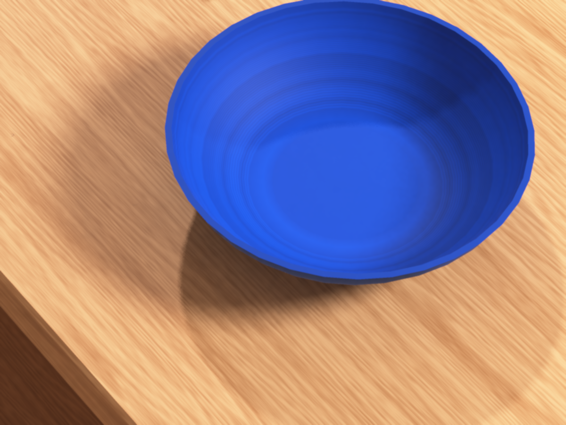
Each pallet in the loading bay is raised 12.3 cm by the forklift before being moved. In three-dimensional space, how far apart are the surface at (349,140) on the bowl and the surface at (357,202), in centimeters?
I'd say 3.8 cm.
